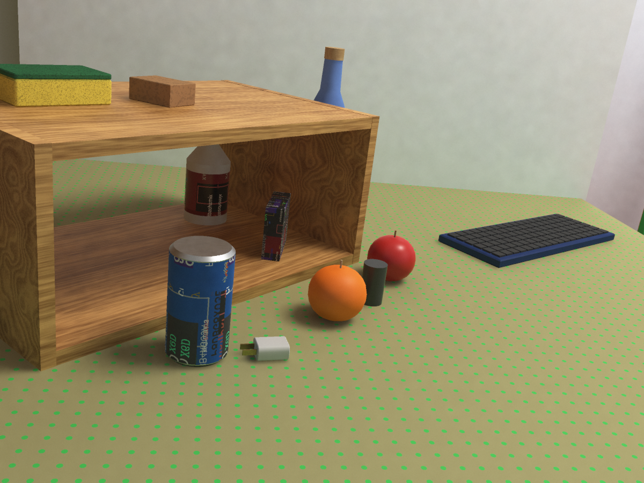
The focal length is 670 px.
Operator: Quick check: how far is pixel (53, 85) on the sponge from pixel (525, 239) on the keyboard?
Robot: 80 cm
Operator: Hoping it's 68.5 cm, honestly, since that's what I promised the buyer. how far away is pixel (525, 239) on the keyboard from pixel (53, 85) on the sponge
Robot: 80 cm
